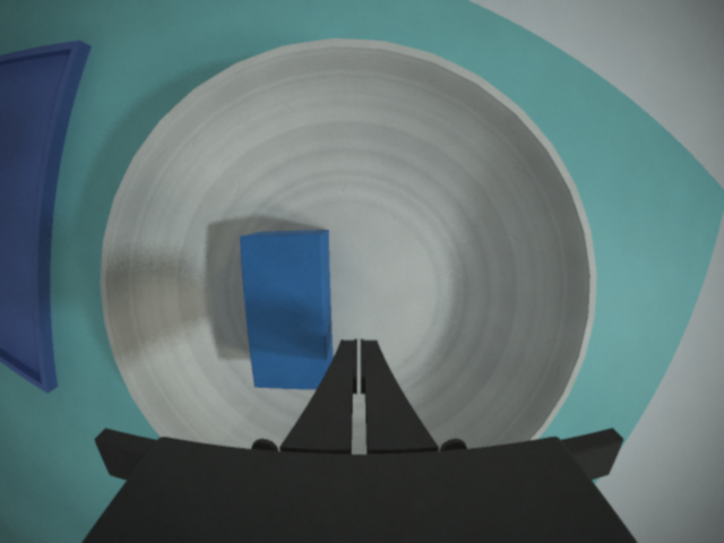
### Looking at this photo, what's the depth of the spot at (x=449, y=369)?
5.9 inches

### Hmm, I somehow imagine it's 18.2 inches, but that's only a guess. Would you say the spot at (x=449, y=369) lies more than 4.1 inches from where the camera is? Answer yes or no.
yes

